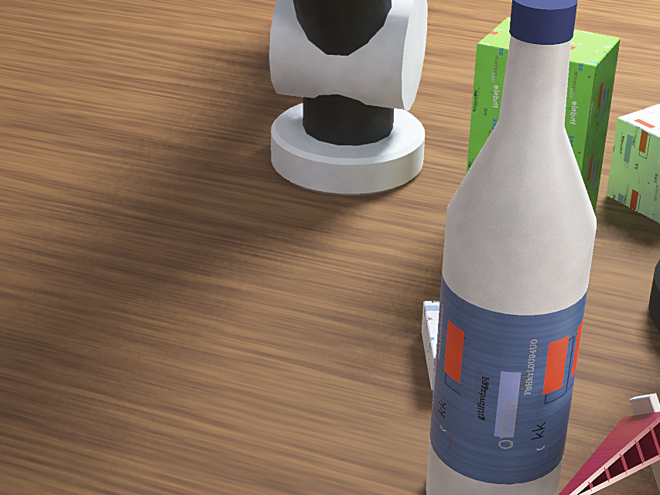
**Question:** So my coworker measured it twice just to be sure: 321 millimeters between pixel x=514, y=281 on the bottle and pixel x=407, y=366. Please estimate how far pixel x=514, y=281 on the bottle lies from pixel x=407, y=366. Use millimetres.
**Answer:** 321 millimeters

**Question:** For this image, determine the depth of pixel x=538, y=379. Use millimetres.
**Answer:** About 876 millimeters

